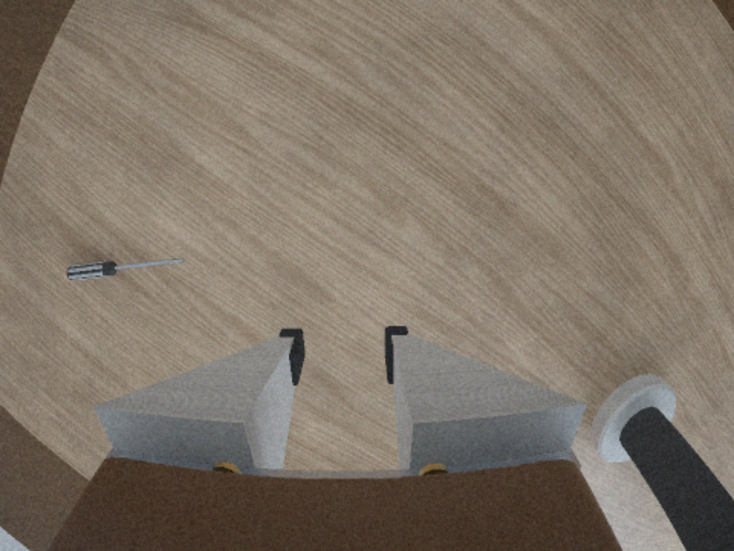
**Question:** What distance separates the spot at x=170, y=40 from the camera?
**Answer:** 0.195 m

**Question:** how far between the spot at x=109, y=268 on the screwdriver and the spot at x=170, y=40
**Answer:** 0.163 m

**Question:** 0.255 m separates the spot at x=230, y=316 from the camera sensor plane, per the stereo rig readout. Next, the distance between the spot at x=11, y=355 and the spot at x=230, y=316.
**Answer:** 0.281 m

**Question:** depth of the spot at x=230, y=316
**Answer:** 0.255 m

